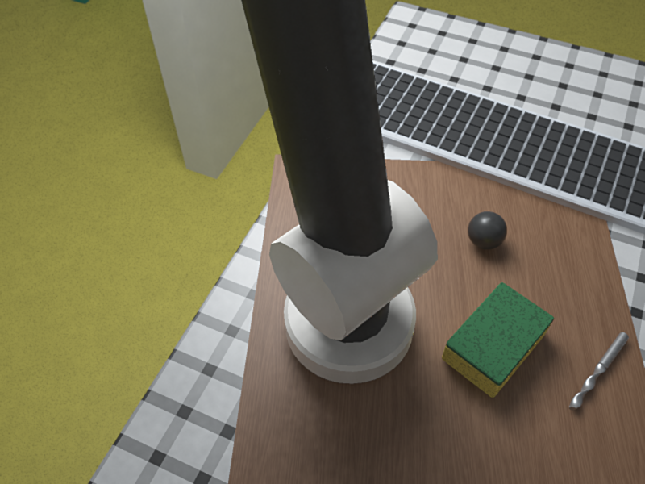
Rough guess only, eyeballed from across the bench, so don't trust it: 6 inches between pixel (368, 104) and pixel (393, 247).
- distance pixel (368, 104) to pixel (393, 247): 5 inches.
